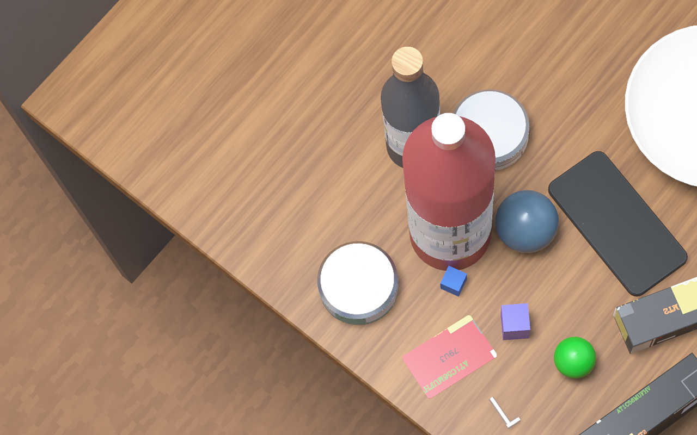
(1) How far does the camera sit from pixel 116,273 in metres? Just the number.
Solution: 2.57
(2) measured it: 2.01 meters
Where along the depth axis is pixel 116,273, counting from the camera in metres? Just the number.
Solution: 2.01
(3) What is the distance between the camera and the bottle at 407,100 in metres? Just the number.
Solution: 1.31
